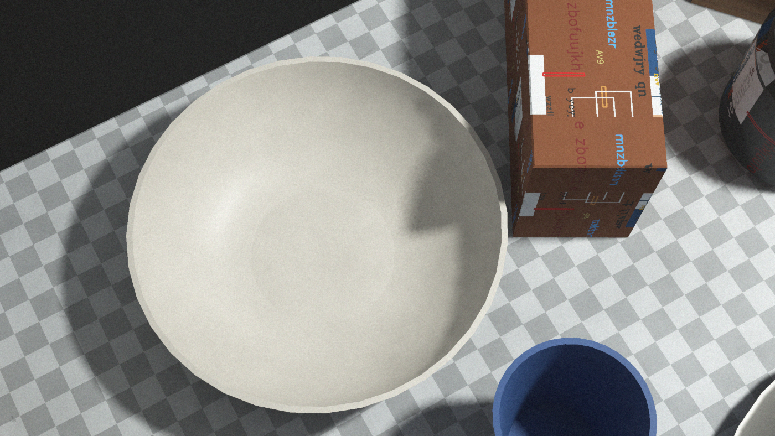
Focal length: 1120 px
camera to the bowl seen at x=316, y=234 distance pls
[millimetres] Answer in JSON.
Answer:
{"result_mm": 597}
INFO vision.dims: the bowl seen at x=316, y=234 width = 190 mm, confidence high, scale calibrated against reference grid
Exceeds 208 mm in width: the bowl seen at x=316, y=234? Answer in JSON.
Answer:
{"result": false}
